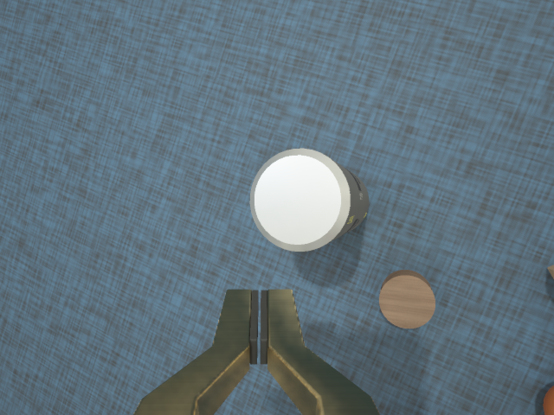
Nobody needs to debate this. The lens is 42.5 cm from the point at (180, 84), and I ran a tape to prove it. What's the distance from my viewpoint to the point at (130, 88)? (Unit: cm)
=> Depth: 44.4 cm.
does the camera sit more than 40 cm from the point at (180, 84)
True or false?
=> True
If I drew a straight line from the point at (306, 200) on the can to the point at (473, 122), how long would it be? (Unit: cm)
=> I get 20.4 cm.
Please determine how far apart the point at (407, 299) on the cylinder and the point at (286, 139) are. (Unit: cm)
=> I get 18.7 cm.
